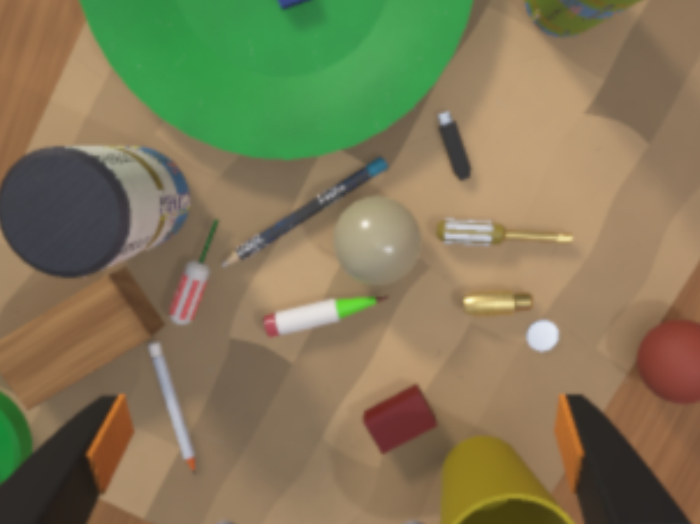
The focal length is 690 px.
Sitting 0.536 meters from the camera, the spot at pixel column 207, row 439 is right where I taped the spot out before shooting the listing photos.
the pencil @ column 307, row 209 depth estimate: 0.495 meters
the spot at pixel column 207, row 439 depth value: 0.536 meters
